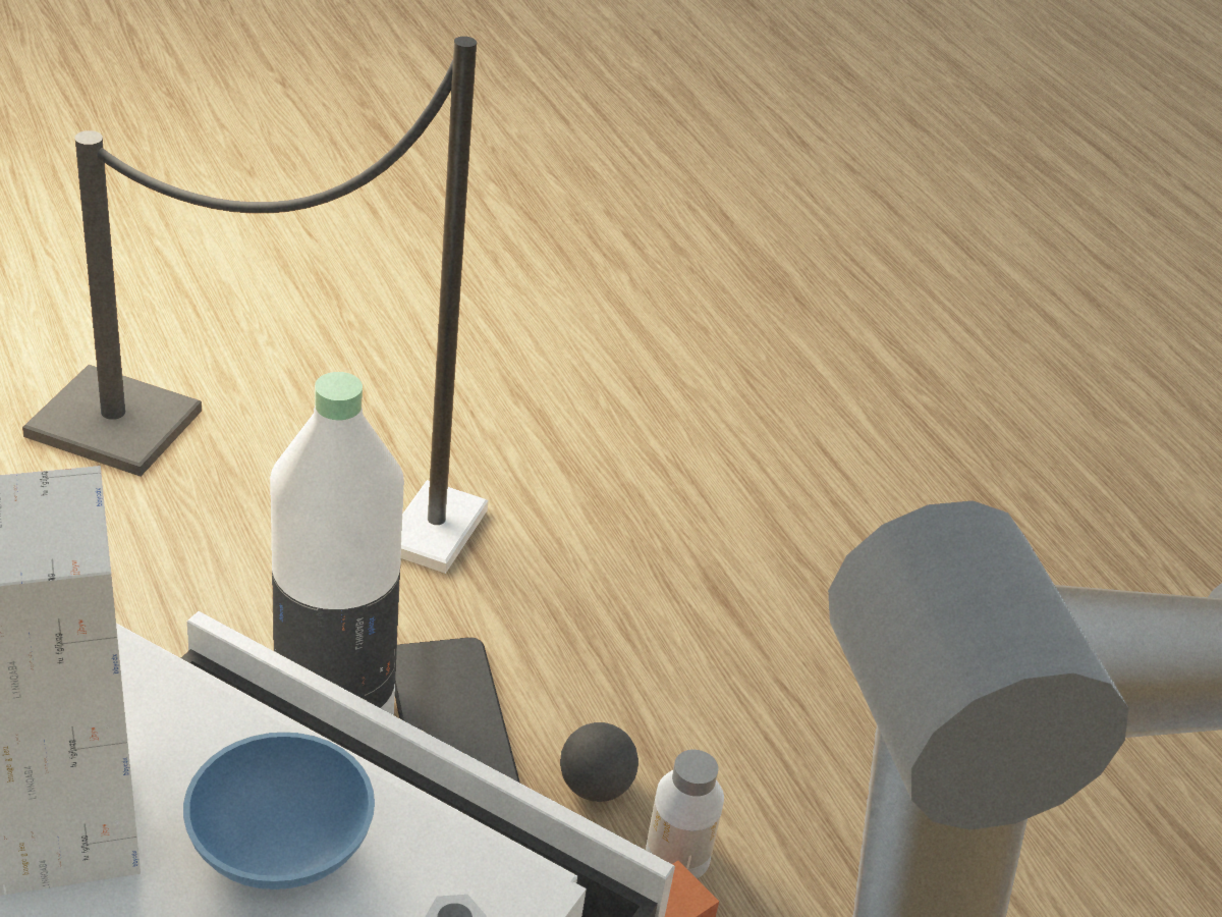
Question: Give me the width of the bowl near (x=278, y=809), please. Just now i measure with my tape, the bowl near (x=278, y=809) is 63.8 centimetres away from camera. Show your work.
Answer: Distance = 63.8 cm (your figure)
Edge pixels: (183, 810), (373, 810)
Size in pixels = 373 - 183 = 190 px
Focal length ≈ 1780 px
Physical size = distance * size in pixels / focal length = 63.8 * 190 / 1780 = 6.8 cm
